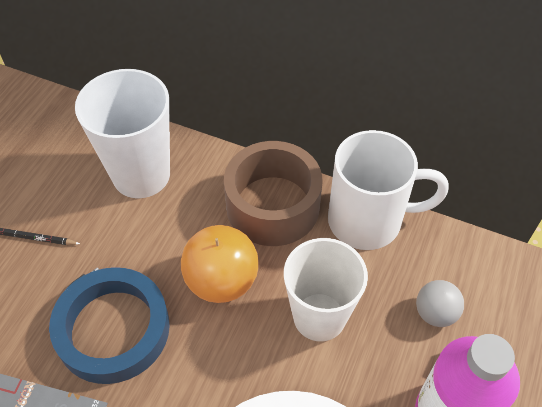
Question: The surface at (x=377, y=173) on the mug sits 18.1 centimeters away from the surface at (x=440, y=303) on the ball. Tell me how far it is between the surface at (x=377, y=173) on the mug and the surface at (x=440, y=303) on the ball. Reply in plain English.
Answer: In the real scene, the surface at (x=377, y=173) on the mug and the surface at (x=440, y=303) on the ball are separated by 18.1 centimeters, point to point.

